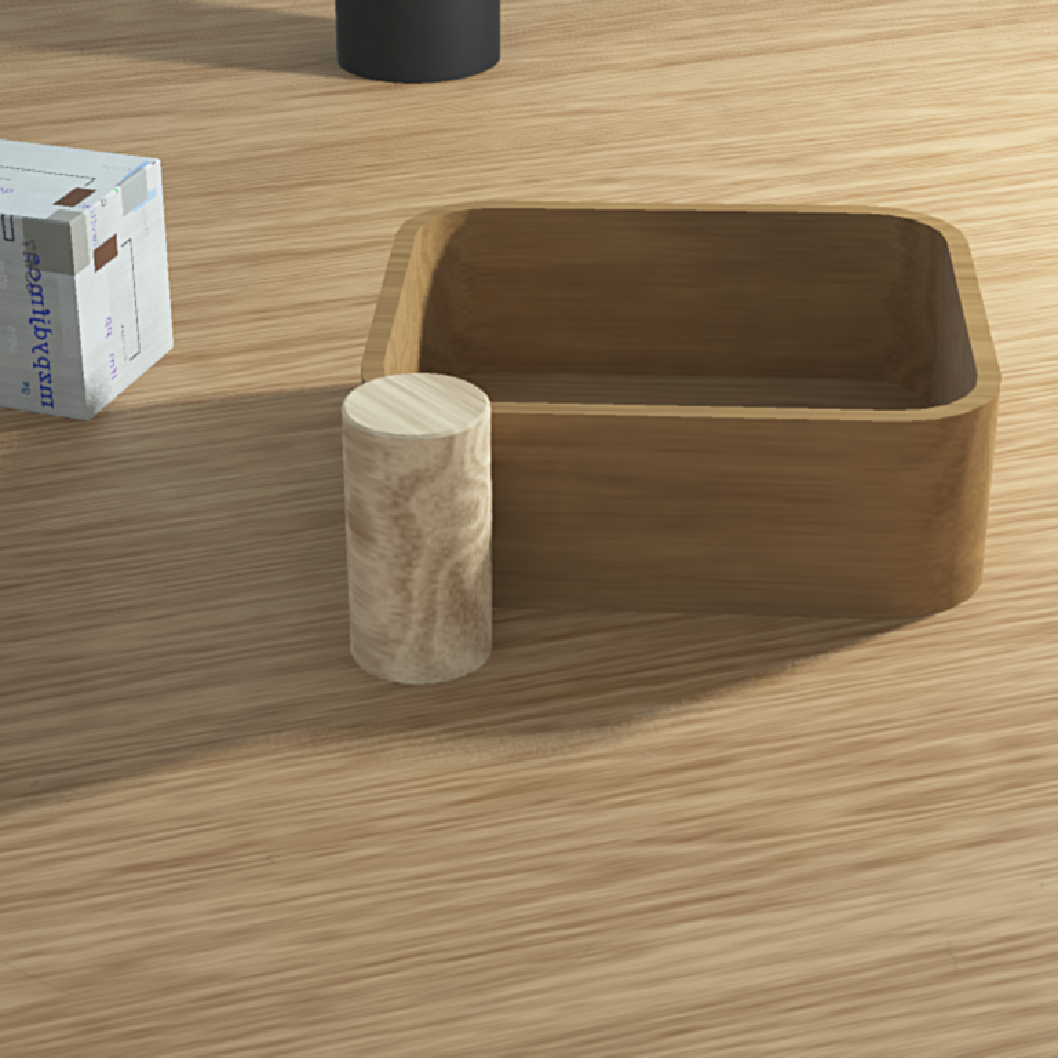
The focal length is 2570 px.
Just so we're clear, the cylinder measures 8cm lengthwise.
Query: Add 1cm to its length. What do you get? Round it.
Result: 9cm
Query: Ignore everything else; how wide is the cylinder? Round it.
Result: approximately 4cm
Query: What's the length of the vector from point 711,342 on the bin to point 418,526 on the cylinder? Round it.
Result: approximately 20cm
